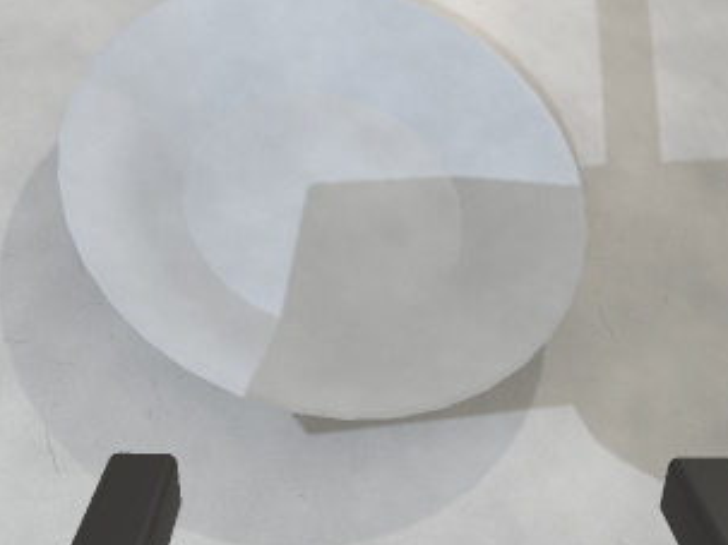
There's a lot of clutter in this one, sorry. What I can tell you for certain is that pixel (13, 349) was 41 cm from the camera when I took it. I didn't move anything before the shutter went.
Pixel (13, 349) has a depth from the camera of 41 cm.
